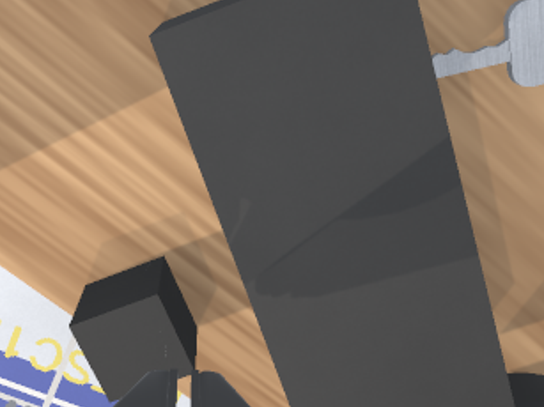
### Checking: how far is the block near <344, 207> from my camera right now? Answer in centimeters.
15 cm.

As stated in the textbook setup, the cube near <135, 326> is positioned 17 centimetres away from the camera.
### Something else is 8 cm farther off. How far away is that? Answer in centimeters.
Going by the figure you gave, it's 25 cm.

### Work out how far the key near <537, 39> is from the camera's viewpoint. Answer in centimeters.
It's 17.8 cm away.

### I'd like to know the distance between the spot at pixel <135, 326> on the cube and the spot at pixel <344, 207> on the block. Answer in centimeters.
6.2 cm

